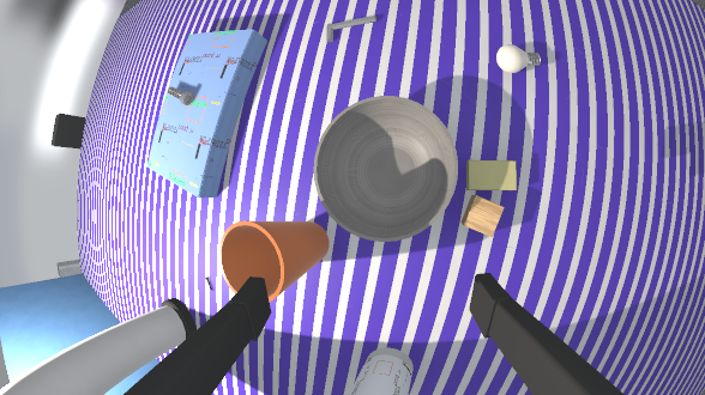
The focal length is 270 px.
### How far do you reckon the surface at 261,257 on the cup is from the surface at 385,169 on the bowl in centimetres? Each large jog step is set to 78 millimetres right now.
14.9 centimeters

